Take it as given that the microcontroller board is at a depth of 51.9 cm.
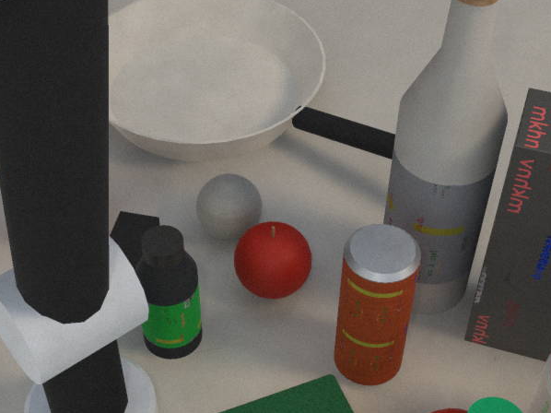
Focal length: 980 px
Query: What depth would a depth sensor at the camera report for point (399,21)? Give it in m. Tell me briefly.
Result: Approximately 1.069 m.
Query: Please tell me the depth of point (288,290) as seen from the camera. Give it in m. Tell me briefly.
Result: Approximately 0.777 m.
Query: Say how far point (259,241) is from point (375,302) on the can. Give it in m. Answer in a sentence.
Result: That's roughly 0.138 m.
